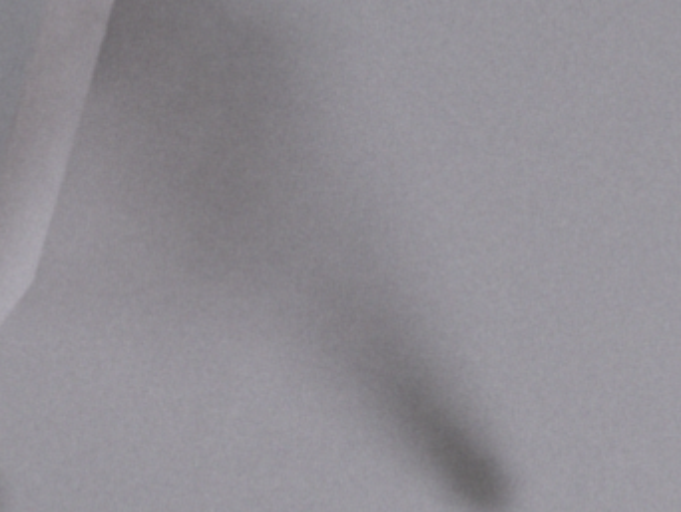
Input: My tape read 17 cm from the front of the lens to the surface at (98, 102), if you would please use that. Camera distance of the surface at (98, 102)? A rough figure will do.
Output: 17 cm
